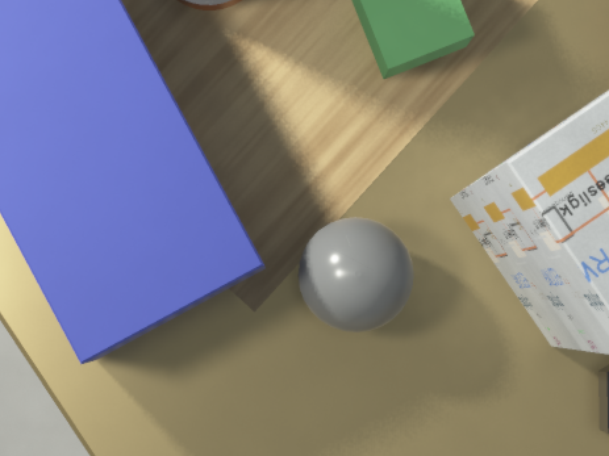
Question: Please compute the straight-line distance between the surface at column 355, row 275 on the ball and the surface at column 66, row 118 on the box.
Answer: Straight line: 4.6 inches.

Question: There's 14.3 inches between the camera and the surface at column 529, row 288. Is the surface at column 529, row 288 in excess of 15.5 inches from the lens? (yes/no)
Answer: No

